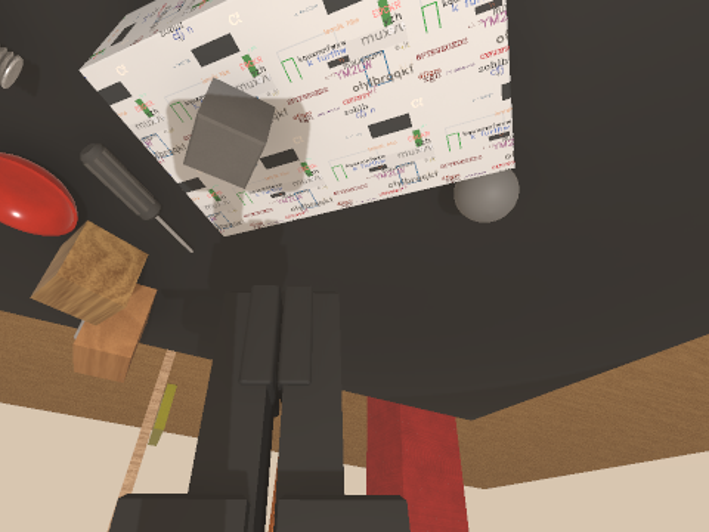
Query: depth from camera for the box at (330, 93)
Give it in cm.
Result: 18 cm
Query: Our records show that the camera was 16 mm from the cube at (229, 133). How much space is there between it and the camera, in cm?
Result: I think there's been a mix-up: it looks like 16.3 cm, not 16 mm.
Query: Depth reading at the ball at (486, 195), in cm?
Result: 25.8 cm
